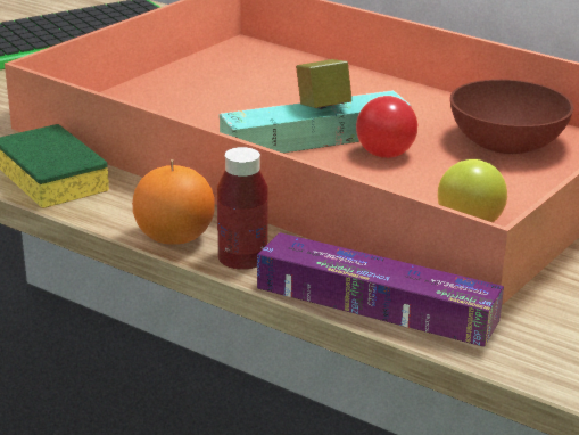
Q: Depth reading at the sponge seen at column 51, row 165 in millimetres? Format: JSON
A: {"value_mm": 1172}
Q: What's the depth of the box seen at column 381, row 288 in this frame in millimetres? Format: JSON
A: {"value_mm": 980}
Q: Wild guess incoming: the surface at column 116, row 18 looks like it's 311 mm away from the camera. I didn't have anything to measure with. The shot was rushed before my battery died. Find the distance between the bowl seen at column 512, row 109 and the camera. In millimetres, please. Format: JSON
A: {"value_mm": 1346}
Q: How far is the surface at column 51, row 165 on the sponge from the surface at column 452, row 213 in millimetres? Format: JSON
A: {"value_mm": 405}
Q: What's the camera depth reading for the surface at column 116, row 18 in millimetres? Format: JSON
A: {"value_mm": 1608}
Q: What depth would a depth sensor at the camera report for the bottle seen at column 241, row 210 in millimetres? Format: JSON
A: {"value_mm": 1038}
